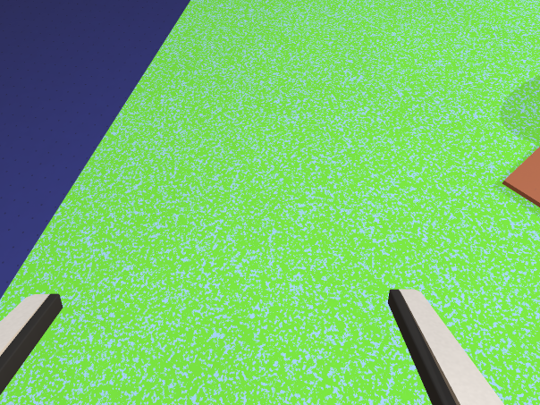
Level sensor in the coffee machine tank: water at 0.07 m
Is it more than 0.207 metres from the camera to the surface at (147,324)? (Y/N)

N

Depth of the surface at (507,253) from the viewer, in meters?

0.153 metres

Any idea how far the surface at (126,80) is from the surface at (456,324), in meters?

1.85 metres

